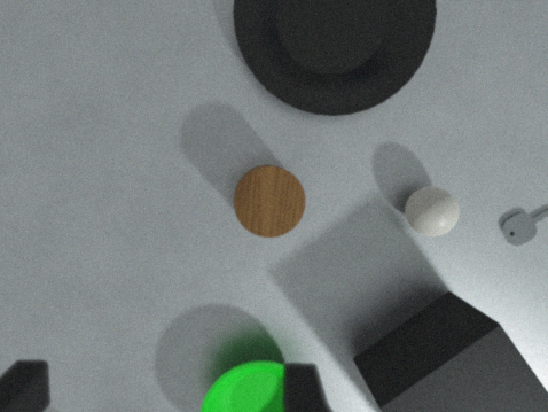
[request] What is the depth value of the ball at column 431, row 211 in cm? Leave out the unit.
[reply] 34.9
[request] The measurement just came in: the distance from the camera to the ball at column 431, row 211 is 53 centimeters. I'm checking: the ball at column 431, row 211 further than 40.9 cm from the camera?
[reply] yes
